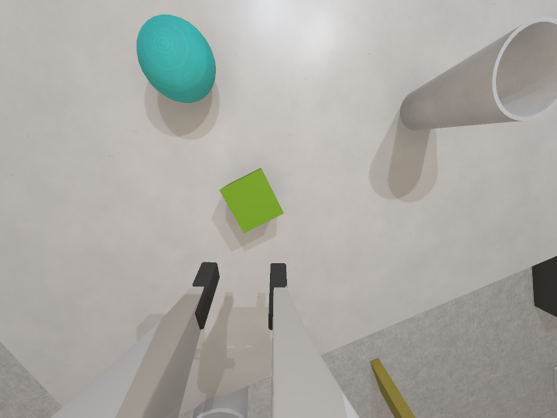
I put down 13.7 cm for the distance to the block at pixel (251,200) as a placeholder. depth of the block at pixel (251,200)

20 cm

